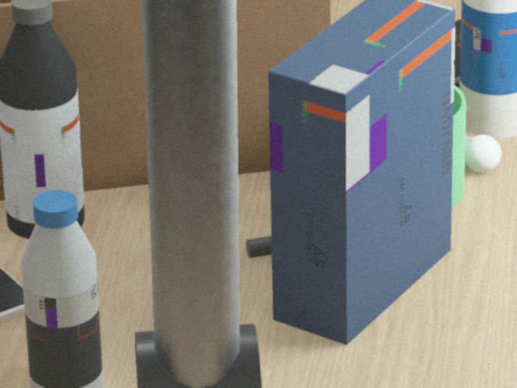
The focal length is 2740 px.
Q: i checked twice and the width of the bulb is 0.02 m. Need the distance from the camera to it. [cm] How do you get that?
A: Physical span = 2.0 cm (given)
Edge pixels: (465, 153), (500, 153)
Span in pixels = 500 − 465 = 35 px
Distance = focal length × physical span ÷ span in pixels = 2740 × 2.0 ÷ 35 = 156.6 cm
